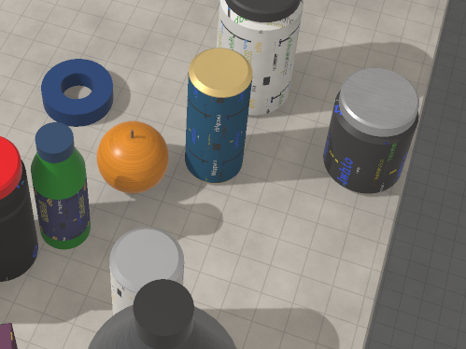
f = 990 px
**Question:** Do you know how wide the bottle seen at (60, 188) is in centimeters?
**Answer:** 4.2 cm.

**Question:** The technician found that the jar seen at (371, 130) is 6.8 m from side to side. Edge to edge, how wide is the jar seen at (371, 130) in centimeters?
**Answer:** That 6.8 m doesn't fit this picture. I'd estimate 6.8 cm.

